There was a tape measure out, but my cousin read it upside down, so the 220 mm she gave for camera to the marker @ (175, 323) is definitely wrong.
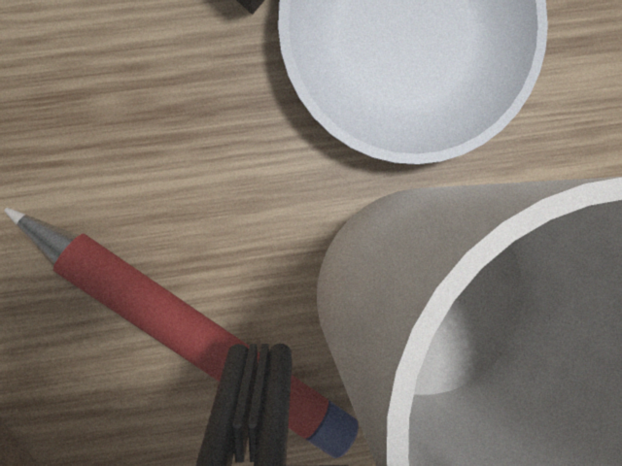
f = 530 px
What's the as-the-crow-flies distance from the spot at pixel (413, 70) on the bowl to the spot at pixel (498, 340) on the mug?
around 93 mm

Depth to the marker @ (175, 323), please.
around 158 mm

